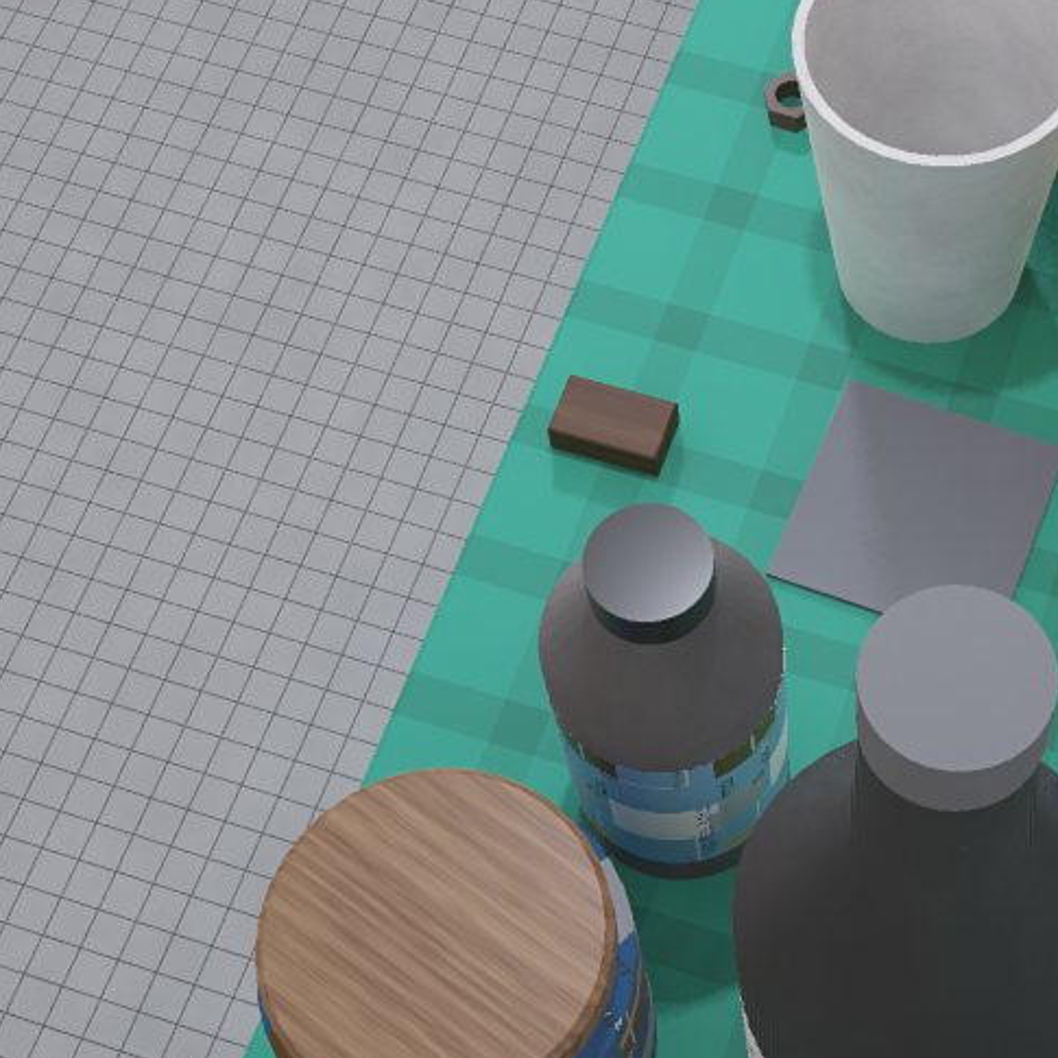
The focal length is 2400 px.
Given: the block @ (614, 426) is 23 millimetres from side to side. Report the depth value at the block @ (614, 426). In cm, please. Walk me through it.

Actual size ≈ 2.3 cm (from the question)
Edges: (603, 462), (624, 388)
Size in pixels = √((624 - 603)² + (462 - 388)²) = 77 px
Depth = focal length × actual size / size in pixels = 2400 × 2.3 / 77 = 71.7 cm
